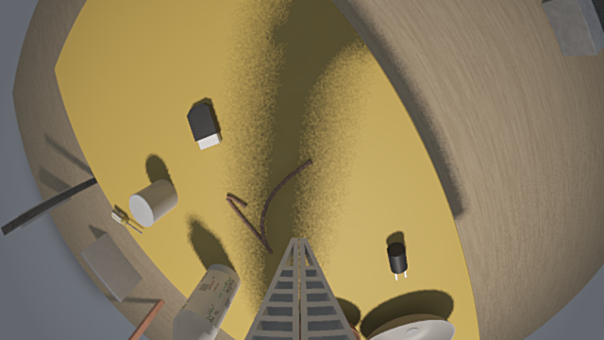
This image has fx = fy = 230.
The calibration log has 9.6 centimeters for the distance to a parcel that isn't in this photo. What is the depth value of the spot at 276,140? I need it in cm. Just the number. 25
